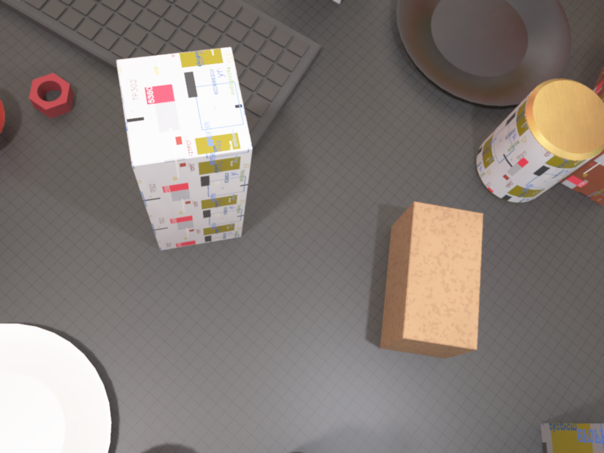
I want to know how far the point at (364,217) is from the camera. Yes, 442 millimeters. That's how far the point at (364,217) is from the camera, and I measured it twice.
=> 442 millimeters
